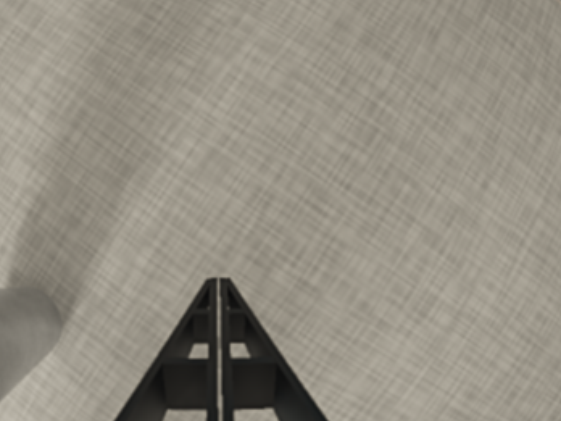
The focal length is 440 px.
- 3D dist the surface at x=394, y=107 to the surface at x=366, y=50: 5cm
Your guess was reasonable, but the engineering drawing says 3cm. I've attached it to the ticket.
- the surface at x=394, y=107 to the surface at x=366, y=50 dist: 3cm
